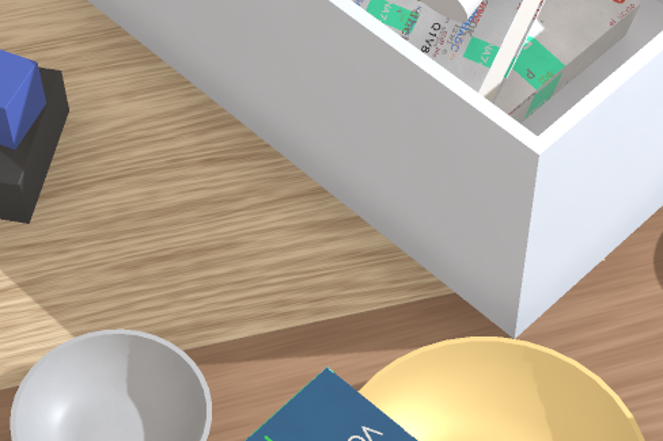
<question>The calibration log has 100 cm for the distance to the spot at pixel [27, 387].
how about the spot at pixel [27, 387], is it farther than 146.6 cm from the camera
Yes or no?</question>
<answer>No</answer>
